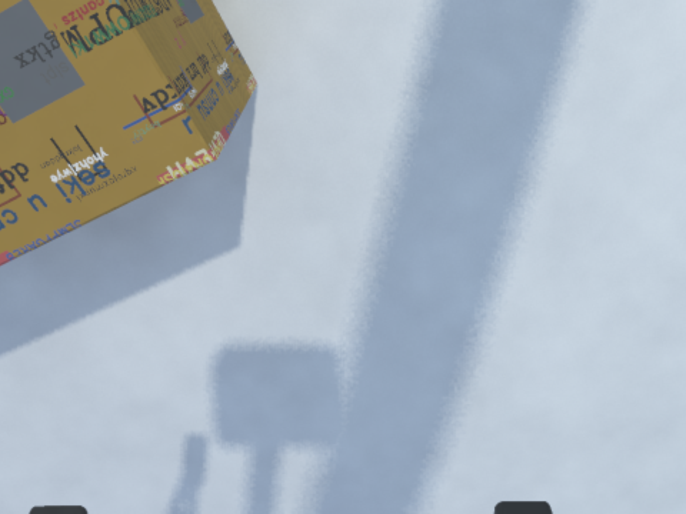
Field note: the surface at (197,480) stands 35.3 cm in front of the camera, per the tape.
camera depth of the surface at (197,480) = 35.3 cm
